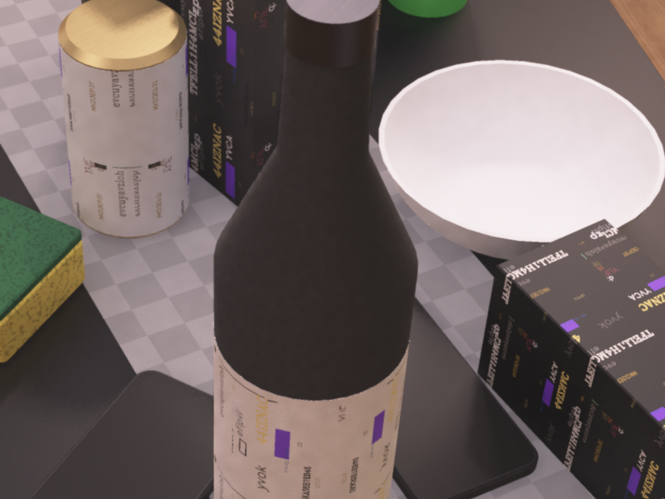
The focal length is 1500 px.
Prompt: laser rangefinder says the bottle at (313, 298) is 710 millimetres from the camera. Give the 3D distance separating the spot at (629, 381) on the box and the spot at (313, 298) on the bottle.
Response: approx. 276 millimetres

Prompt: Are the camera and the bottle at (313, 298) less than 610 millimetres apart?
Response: no

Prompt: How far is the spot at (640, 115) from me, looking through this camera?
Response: approx. 1164 millimetres

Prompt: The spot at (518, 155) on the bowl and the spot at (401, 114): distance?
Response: approx. 110 millimetres

